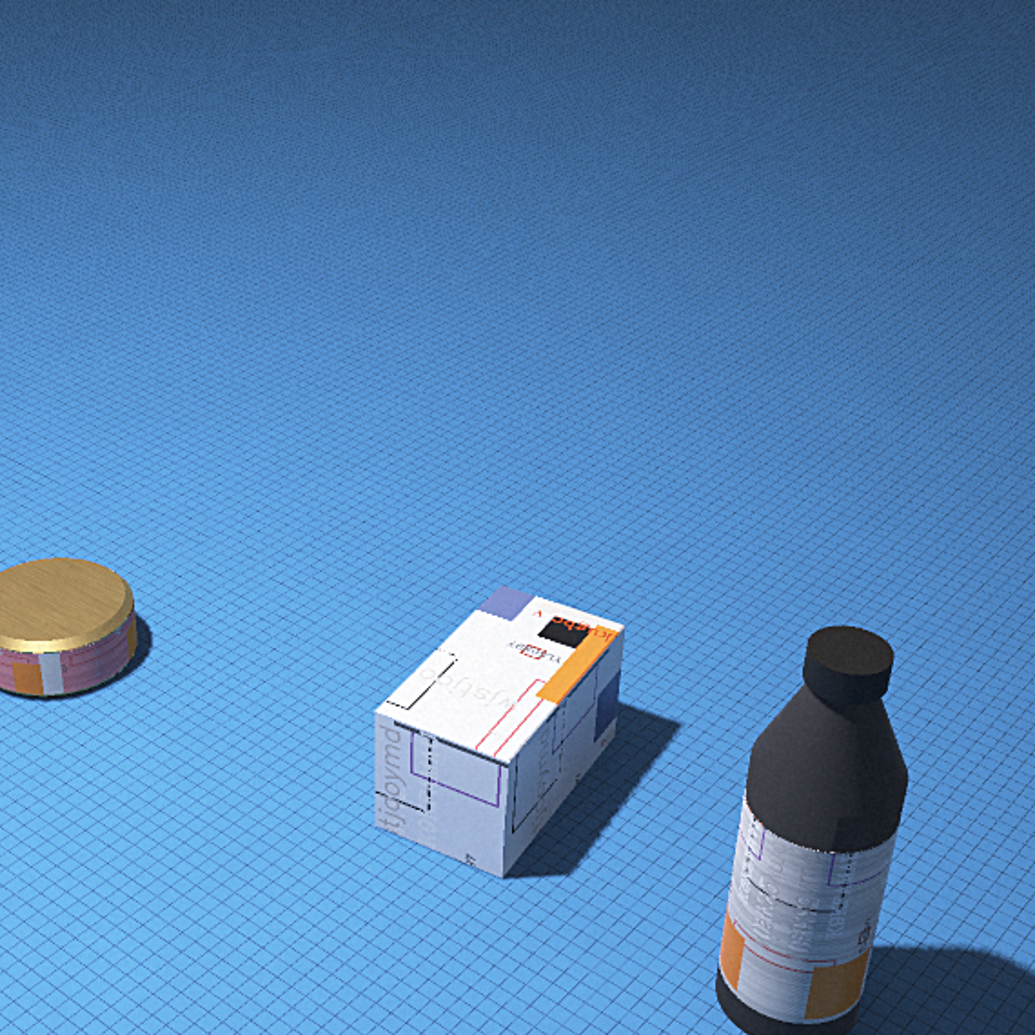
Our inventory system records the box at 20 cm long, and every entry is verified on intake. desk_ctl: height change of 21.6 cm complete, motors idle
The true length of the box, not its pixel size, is 20 cm.
